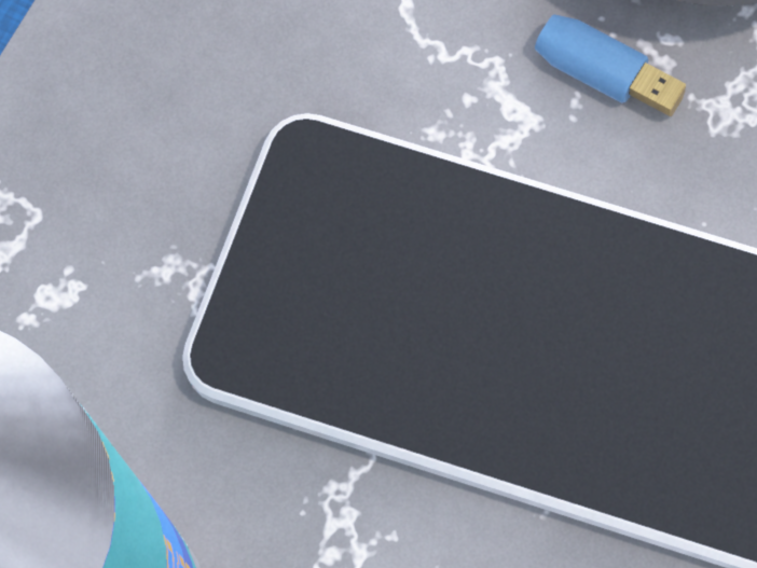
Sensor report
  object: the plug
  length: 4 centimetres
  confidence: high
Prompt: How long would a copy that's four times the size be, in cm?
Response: 16 cm

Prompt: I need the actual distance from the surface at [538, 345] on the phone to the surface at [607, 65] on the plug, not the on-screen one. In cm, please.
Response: About 7.6 cm

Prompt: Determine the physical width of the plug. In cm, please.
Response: About 1.3 cm

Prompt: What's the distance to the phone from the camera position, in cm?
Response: About 54.1 cm

